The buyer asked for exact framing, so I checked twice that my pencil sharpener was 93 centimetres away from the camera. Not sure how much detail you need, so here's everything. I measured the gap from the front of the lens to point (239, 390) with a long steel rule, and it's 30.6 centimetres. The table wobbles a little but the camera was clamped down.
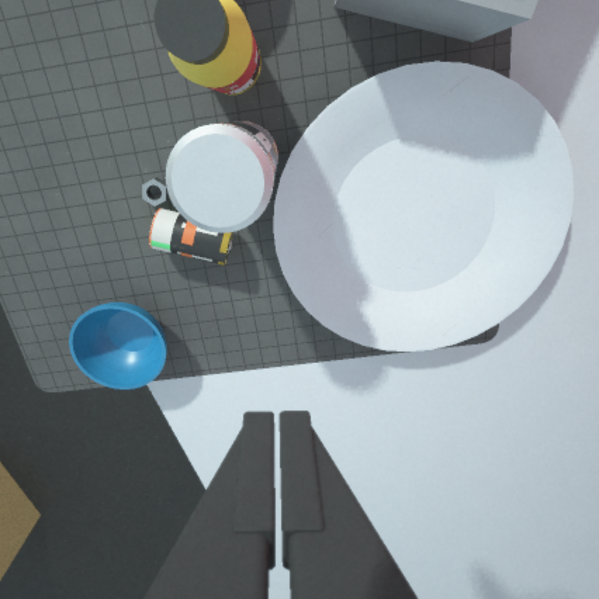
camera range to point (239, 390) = 30.6 centimetres
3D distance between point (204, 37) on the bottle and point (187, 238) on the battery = 12.4 centimetres
